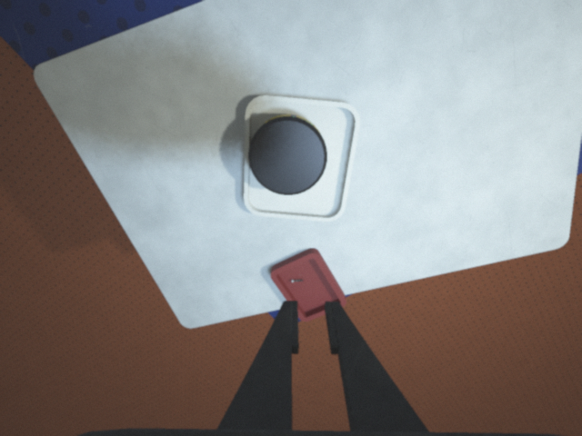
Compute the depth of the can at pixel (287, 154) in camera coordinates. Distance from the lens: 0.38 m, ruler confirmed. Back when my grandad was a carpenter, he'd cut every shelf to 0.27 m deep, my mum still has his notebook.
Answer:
0.38 m
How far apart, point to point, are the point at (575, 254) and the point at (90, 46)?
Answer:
~2.2 m
